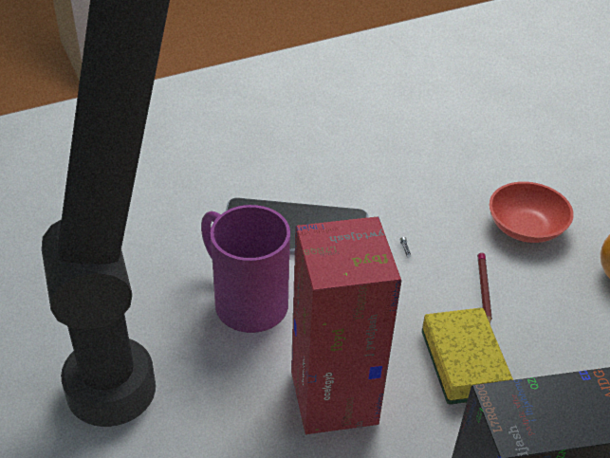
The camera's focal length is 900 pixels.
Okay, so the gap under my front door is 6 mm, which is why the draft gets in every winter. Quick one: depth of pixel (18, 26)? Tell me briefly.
Depth: 2653 mm.
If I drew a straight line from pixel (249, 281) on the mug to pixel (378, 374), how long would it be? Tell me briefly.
My estimate is 152 mm.
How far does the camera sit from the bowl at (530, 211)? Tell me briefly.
That's 999 mm.
